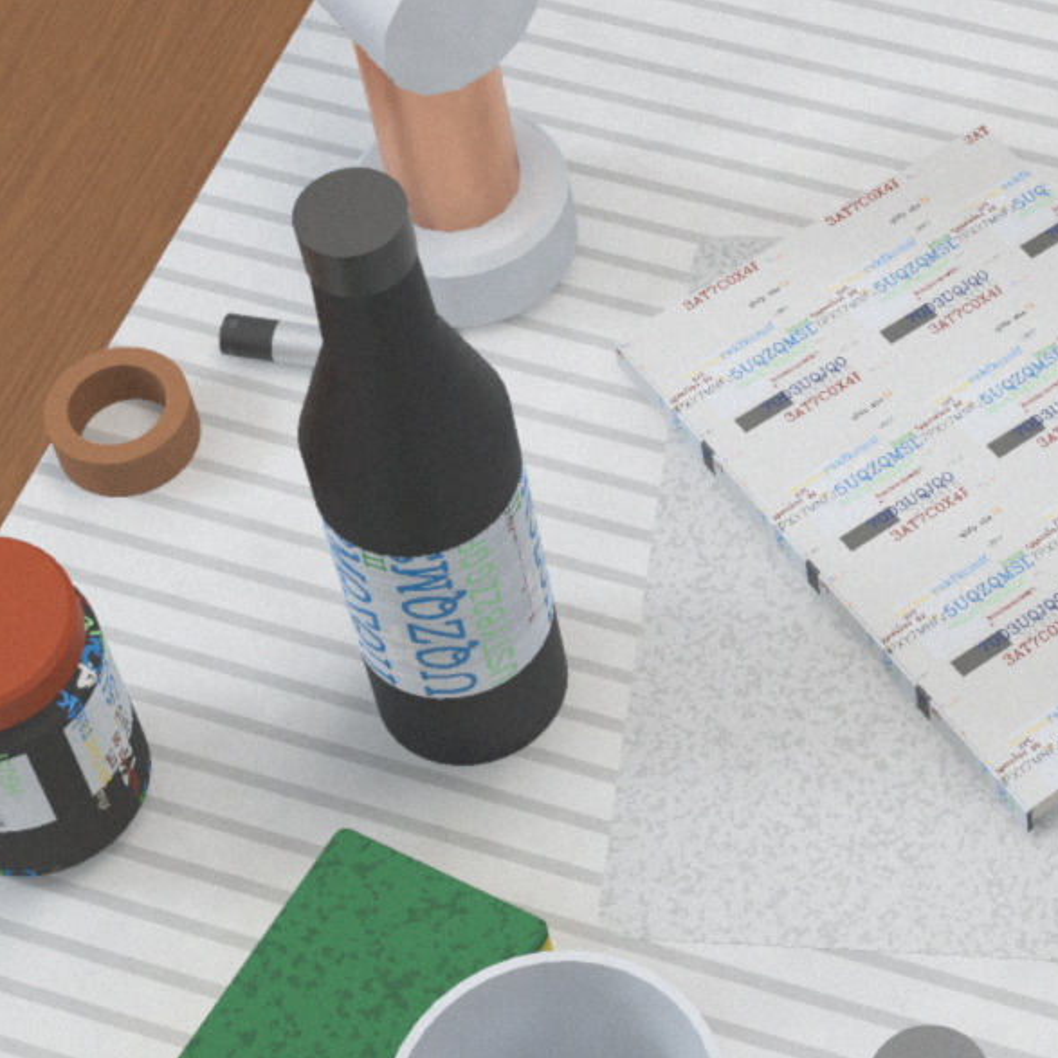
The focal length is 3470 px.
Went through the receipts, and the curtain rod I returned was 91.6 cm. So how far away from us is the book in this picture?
approximately 110.6 cm

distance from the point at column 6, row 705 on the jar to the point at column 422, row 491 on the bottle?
approximately 13.6 cm

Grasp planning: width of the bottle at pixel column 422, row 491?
approximately 5.8 cm

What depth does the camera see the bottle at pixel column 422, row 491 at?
approximately 94.9 cm

